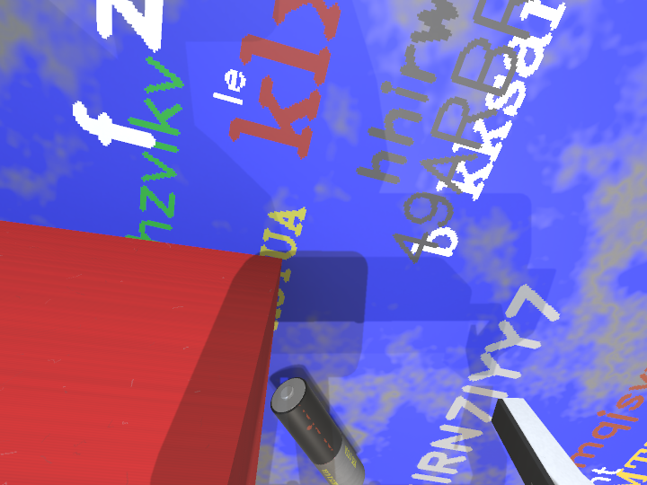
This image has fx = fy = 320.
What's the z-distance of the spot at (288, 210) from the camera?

0.09 m

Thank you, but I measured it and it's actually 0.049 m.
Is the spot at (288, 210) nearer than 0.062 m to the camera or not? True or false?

True

